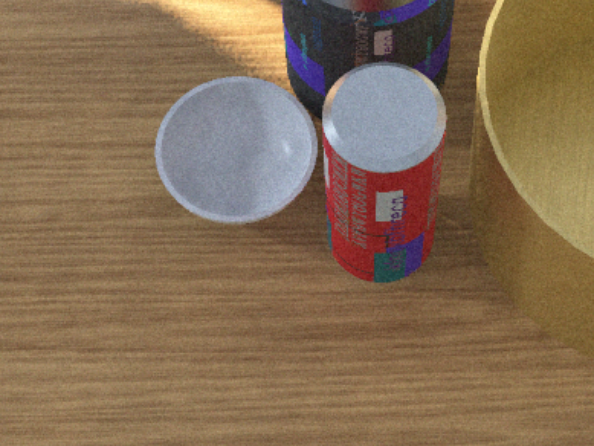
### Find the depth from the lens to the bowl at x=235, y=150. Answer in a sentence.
The bowl at x=235, y=150 sits 79 cm from the camera.

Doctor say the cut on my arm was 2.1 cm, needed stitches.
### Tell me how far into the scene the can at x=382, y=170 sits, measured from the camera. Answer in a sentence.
The depth at the can at x=382, y=170 is 64.2 cm.

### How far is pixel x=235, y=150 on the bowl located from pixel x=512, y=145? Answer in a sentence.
As the crow flies, pixel x=235, y=150 on the bowl to pixel x=512, y=145 is 14.2 cm.

